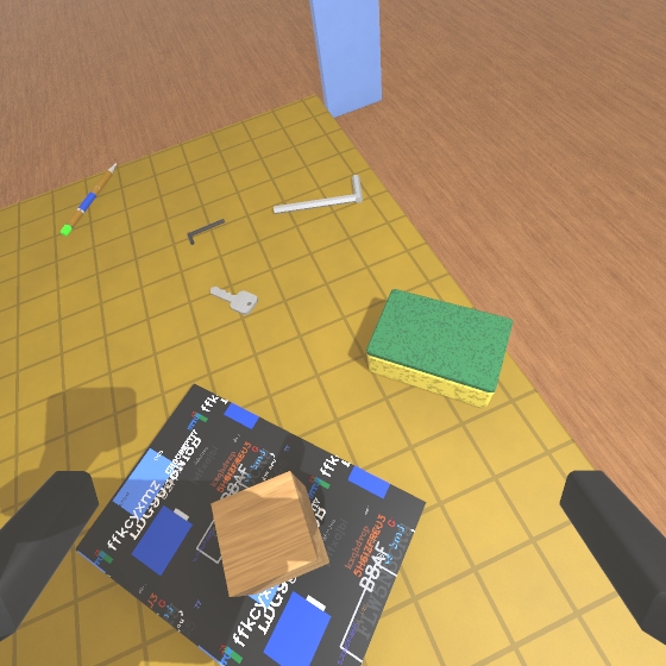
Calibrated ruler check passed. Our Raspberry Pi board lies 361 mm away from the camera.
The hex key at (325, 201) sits 406 mm from the camera.
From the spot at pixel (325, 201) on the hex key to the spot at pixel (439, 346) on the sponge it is 201 mm.
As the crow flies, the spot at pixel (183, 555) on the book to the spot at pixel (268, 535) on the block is 80 mm.
